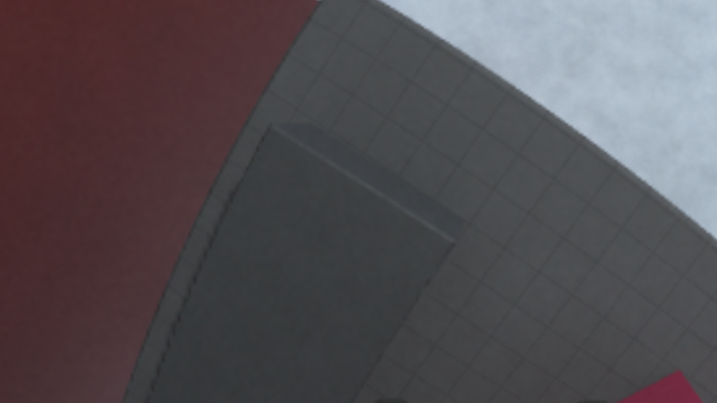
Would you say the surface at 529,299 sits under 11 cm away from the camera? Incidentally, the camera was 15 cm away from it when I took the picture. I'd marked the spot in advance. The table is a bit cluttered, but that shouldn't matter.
nope

